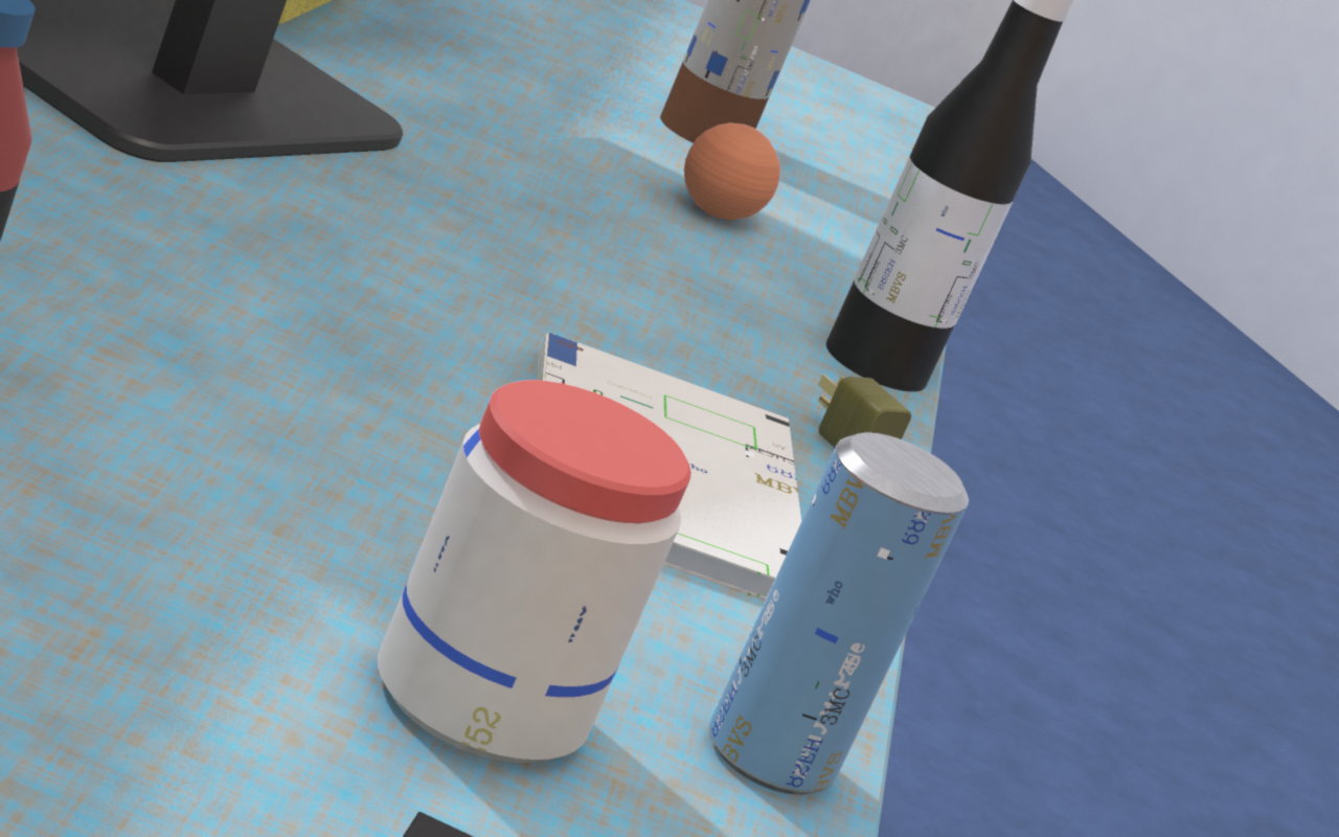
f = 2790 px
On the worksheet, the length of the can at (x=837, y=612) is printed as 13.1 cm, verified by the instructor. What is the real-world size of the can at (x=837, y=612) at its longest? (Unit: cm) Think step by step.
Real size = 13.1 cm (as stated)
No estimate is needed, so the answer is 13.1 cm.
